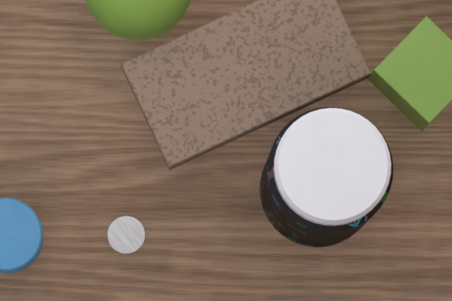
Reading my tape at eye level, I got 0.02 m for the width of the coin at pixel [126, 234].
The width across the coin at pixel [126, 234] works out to 0.02 m.
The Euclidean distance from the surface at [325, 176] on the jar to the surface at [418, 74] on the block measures 0.13 m.
